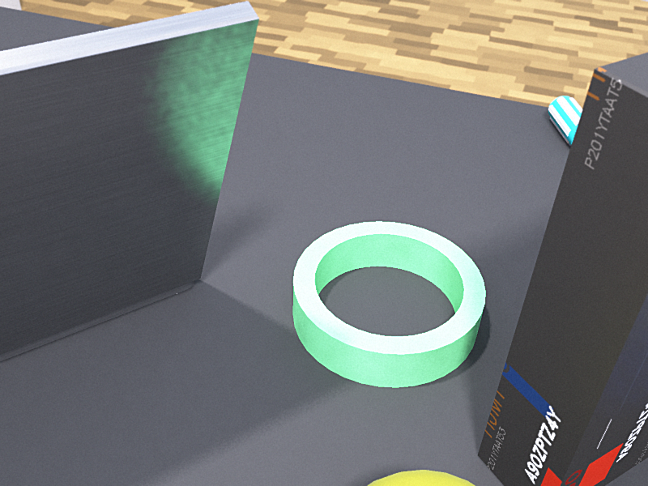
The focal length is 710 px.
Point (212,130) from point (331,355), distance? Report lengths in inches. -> They're about 5.1 inches apart.
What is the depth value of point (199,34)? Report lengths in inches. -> Looks like 8.6 inches.
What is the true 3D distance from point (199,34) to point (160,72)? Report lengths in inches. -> My estimate is 0.7 inches.
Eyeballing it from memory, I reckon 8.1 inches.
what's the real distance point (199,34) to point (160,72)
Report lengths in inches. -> It's about 0.7 inches.
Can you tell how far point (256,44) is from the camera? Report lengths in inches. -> Around 94.3 inches.
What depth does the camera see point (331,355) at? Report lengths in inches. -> Somewhere near 13.4 inches.
